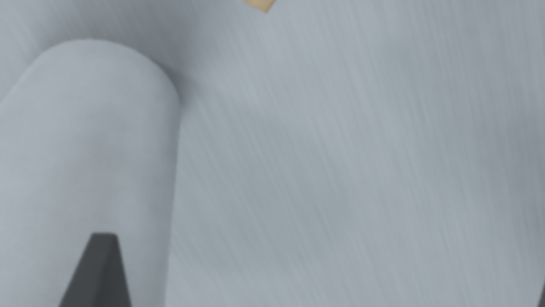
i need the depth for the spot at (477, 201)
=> Roughly 281 millimetres
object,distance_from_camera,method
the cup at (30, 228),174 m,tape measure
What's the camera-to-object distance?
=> That 174 m doesn't fit this picture. I'd estimate 174 millimetres.
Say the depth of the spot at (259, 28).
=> Roughly 238 millimetres
